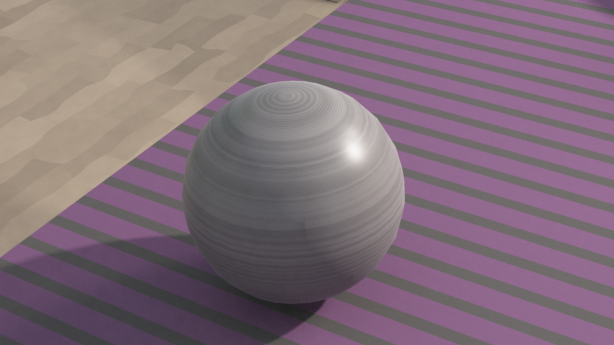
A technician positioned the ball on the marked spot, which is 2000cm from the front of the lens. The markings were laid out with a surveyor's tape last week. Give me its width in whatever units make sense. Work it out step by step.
2000cm can't be right, so I'll go by the picture.
Depth ≈ 35.2 cm
Edge pixels: (201, 253), (385, 131)
Apparent span = √((385 - 201)² + (253 - 131)²) = 221 px
Focal length ≈ 1210 px
Physical span = depth · apparent span / focal length = 35.2 · 221 / 1210 = 6.4 cm
